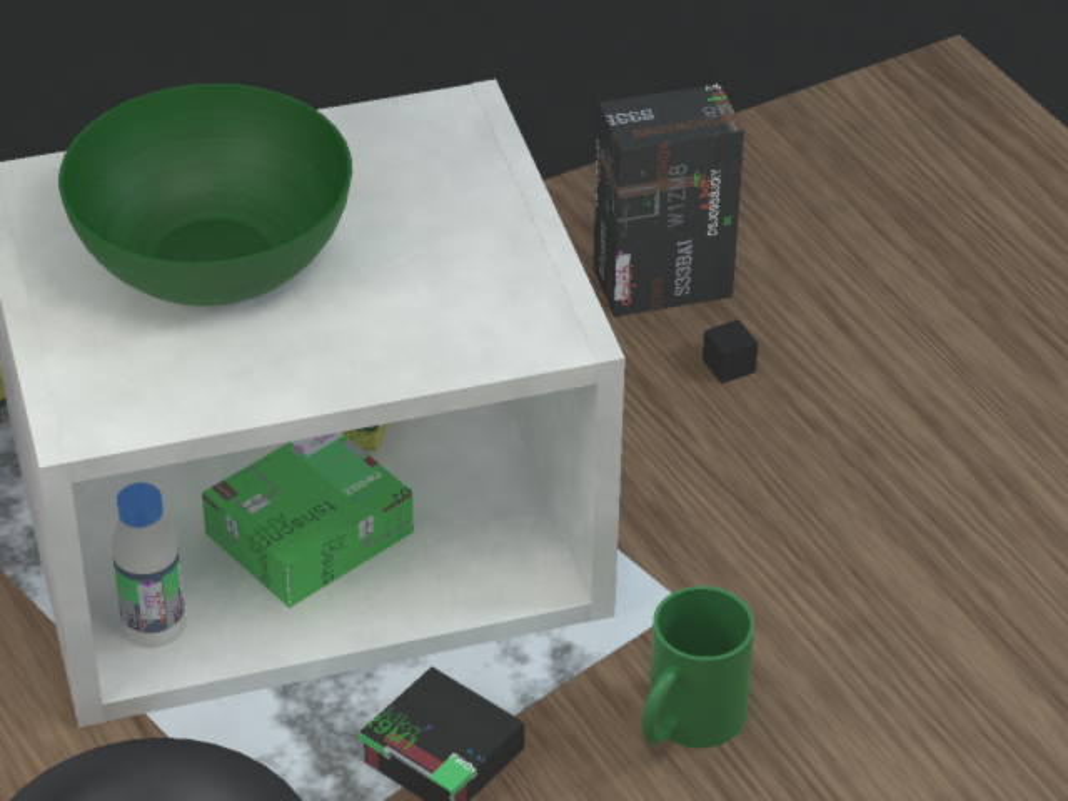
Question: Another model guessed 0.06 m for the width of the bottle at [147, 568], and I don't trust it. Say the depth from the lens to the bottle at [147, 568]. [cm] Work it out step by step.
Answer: Physical span: about 4.4 cm
Edge pixels: (114, 568), (178, 561)
Span in the image = sqrt((178 - 114)^2 + (568 - 561)^2) = 64 px
Focal length: about 2900 px
Depth = focal length * physical span / span in the image = 2900 * 4.4 / 64 = 199.4 cm
